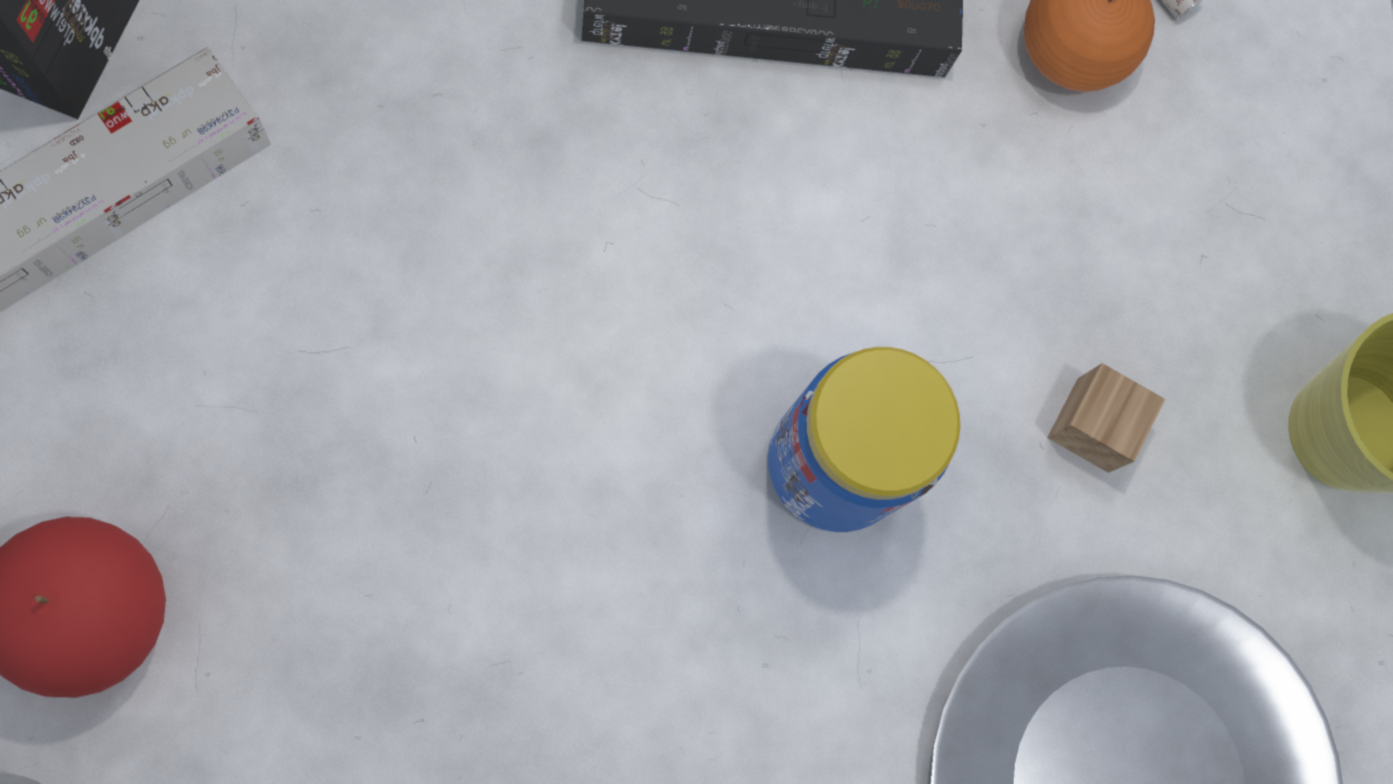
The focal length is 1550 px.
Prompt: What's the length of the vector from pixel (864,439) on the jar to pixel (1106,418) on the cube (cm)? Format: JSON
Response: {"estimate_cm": 16}

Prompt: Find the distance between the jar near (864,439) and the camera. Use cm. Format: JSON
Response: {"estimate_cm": 65.7}

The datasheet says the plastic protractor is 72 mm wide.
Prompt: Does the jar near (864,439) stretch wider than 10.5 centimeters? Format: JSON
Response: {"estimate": false}

